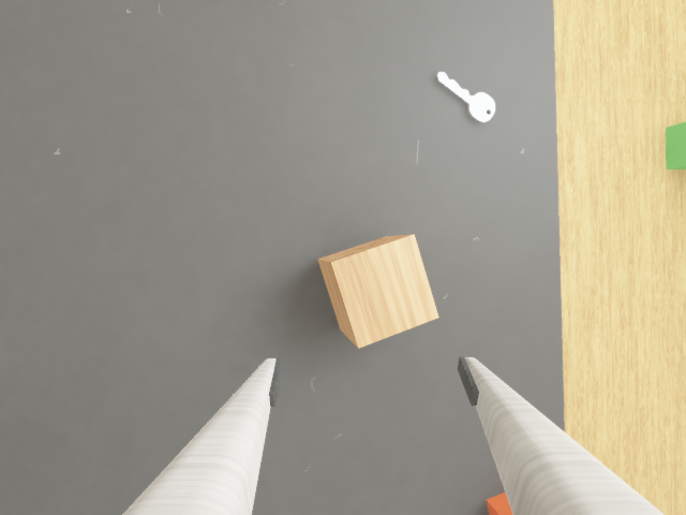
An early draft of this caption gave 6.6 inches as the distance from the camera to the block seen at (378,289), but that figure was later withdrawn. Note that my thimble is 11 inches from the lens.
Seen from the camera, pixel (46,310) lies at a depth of 9.9 inches.
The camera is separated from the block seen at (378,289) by 9.4 inches.
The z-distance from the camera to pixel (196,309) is 10.6 inches.
